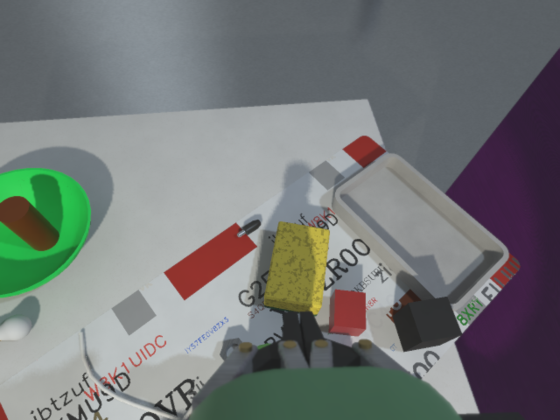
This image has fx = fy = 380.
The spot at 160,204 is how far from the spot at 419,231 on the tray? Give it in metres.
0.338 m.

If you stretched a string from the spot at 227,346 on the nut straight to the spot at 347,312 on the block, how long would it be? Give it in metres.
0.131 m.

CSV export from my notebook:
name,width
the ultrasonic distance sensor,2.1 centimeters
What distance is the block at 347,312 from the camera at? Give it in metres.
0.402 m.

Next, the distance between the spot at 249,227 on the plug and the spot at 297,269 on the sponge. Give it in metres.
0.088 m.

